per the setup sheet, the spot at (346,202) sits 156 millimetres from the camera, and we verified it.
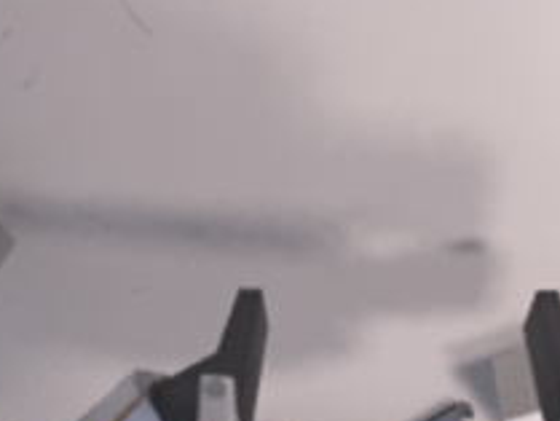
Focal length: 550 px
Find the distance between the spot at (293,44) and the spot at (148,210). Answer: 74 millimetres
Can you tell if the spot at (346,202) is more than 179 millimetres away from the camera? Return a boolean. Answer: false
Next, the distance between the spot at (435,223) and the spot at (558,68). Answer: 58 millimetres
